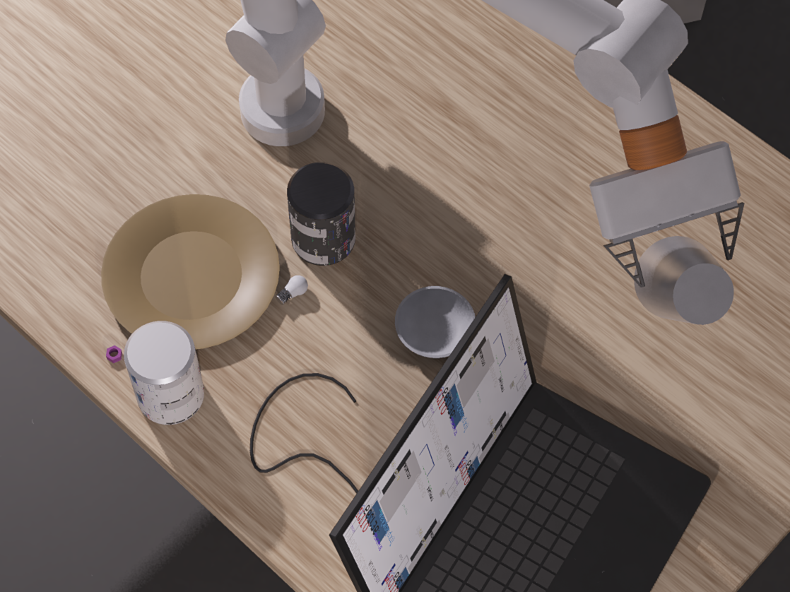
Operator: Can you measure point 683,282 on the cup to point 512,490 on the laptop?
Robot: 29 cm.
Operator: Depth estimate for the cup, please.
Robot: 159 cm.
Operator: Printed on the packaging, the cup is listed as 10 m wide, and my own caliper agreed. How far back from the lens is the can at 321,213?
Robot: 177 cm.
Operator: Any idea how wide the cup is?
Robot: About 10 cm, going by the photo. Is 10 m a typo?
